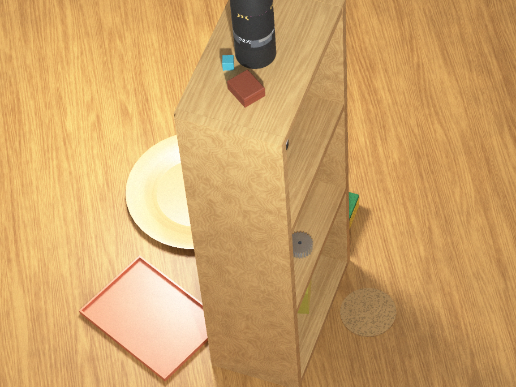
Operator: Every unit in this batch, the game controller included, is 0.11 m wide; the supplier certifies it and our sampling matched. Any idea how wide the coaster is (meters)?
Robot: Roughly 0.1 m
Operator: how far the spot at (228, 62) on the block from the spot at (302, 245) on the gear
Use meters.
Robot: Roughly 0.48 m
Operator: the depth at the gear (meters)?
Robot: Roughly 2.89 m
